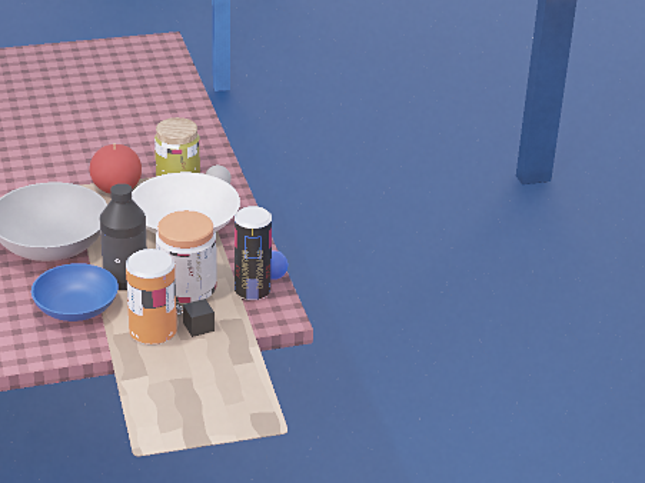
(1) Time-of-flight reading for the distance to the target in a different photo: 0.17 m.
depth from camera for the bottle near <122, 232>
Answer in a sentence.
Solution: It's about 2.09 m away.
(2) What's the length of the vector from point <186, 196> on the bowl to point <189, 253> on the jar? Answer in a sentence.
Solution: It's about 0.28 m.
